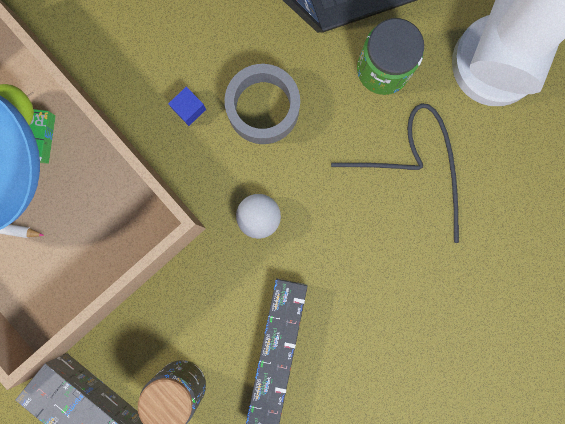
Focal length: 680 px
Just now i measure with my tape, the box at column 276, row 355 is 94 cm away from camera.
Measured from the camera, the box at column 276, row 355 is 94 cm away.
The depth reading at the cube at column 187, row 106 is 96.9 cm.
